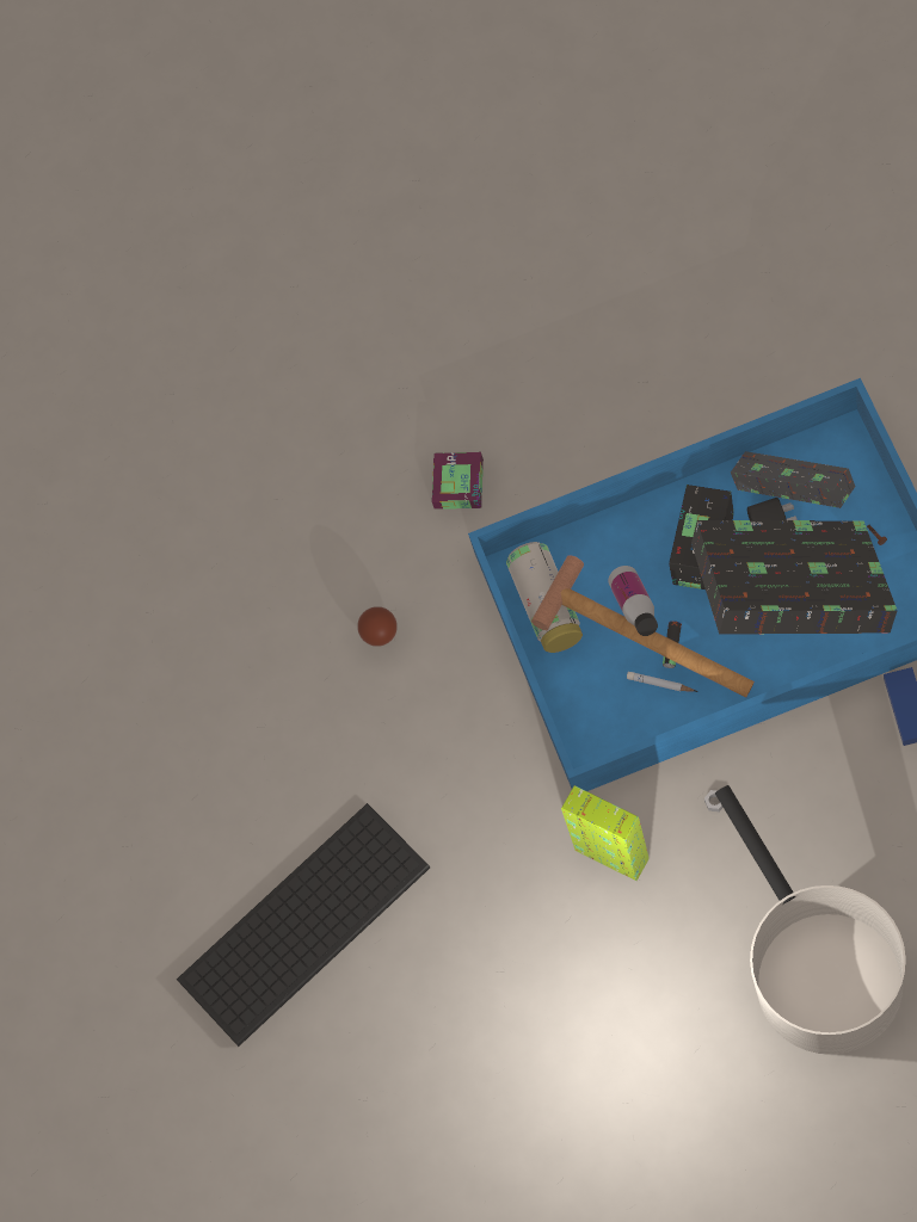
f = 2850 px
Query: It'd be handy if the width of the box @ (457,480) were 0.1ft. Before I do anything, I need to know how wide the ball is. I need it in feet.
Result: Approximately 0.2ft.
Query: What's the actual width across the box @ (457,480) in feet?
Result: Approximately 0.2ft.
